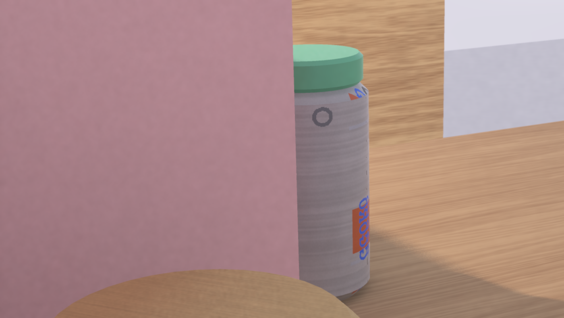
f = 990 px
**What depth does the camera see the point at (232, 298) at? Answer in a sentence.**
Measured from the camera, the point at (232, 298) is 0.225m away.

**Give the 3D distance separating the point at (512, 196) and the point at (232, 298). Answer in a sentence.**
As the crow flies, the point at (512, 196) to the point at (232, 298) is 0.467m.

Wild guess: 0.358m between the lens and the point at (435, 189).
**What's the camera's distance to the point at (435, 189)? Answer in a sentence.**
The depth of the point at (435, 189) is 0.683m.

